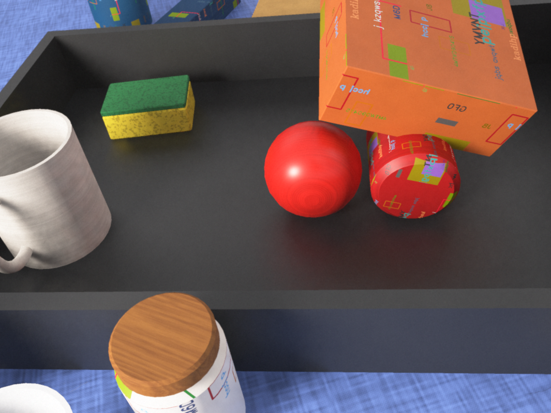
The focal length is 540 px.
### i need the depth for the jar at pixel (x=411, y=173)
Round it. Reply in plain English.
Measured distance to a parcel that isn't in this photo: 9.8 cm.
The depth at the jar at pixel (x=411, y=173) is 42 cm.

